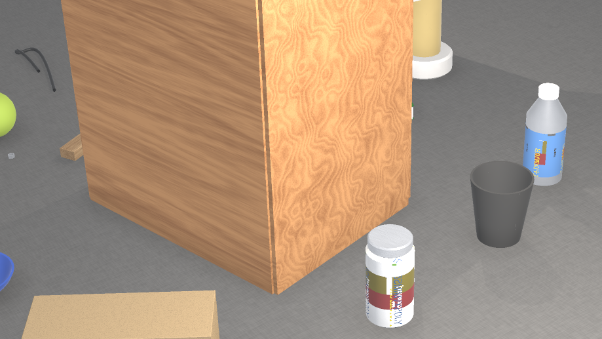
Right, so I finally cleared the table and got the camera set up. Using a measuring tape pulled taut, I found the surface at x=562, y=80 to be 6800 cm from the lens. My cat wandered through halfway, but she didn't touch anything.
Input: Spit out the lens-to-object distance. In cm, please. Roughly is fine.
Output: 6800 cm can't be right. It looks like about 216 cm.
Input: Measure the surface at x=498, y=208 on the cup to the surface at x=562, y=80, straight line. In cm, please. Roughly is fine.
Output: approx. 55 cm
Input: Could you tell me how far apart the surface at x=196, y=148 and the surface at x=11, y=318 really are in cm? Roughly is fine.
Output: approx. 33 cm
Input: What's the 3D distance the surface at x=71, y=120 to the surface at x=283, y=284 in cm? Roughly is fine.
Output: approx. 61 cm
